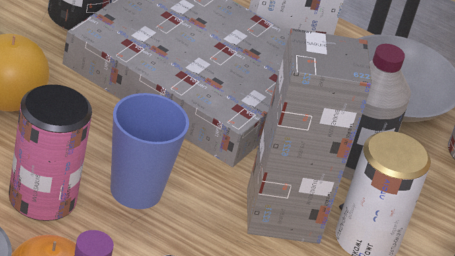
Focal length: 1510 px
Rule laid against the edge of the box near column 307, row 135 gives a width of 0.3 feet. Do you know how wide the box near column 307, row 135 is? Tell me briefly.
The span of the box near column 307, row 135 from edge to edge is 0.3 feet.
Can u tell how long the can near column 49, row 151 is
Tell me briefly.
The overall length of the can near column 49, row 151 works out to 0.5 feet.
